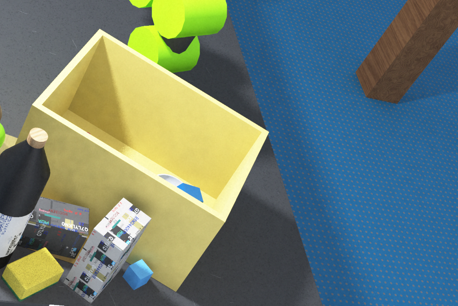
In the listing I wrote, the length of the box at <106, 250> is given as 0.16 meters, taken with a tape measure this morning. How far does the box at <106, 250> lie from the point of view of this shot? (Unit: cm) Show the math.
Actual size = 16.0 cm, as given
Edges: (79, 294), (133, 205)
Size in pixels = sqrt((133 - 79)**2 + (294 - 205)**2) = 104 px
Focal length ~ 930 px
Distance = focal length * actual size / size in pixels = 930 * 16.0 / 104 = 143.1 cm
